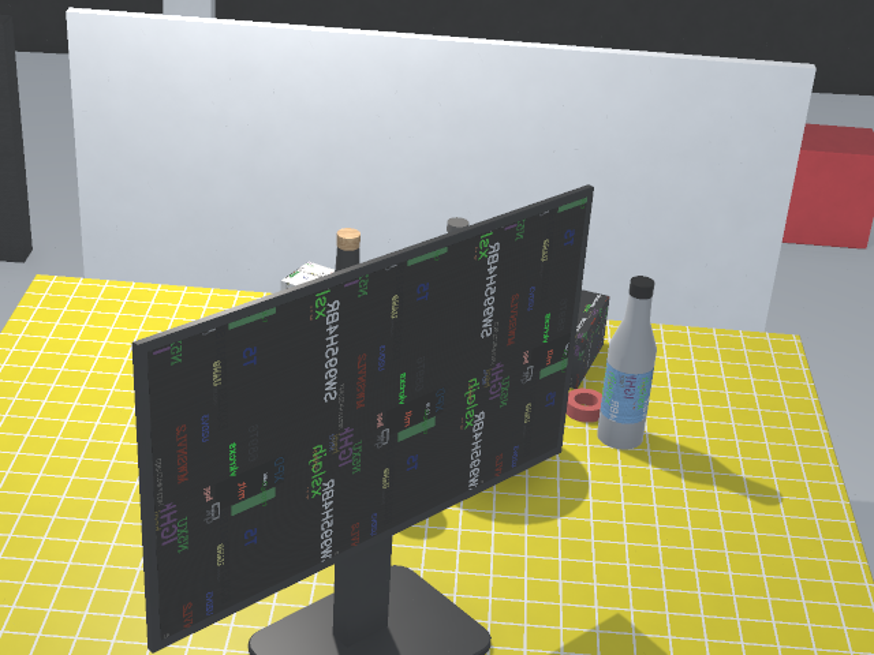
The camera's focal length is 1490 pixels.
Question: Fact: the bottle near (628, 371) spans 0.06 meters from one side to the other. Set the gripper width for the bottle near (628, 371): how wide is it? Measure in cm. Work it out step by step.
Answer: Physical size = 6.0 cm, as given
There's nothing to calculate: the width is 6.0 cm.
